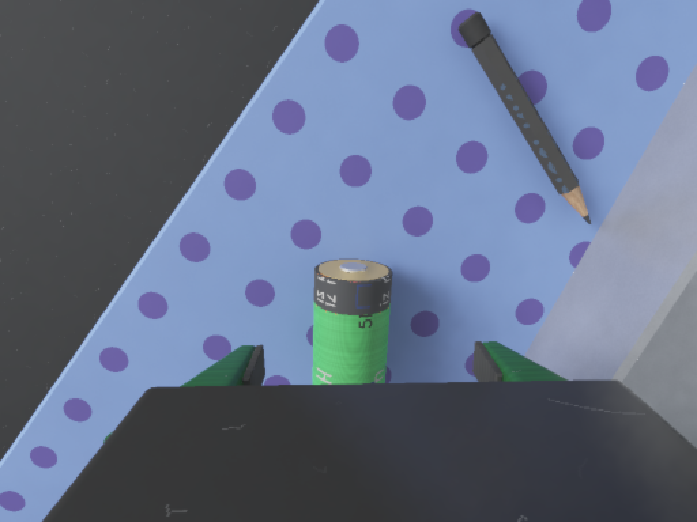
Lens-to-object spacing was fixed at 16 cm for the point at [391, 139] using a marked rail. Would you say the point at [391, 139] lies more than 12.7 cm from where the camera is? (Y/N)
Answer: Y
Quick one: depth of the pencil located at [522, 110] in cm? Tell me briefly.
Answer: The range from the camera to the pencil located at [522, 110] is 15.1 cm.
